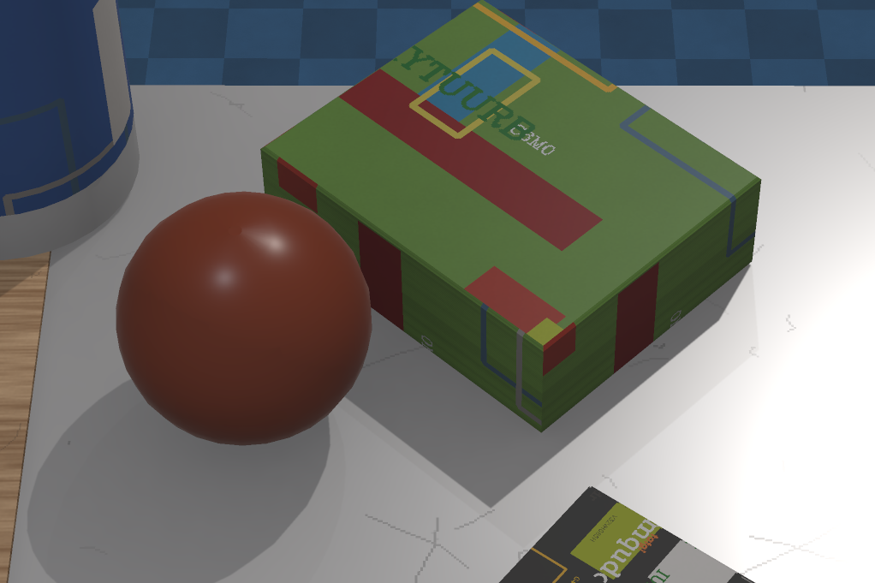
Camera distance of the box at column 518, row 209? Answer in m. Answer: 0.59m
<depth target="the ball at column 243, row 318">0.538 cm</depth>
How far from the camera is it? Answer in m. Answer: About 0.538m, going by the photo. Is 0.538 cm a typo?
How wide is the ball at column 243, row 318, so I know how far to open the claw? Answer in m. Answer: 0.055m
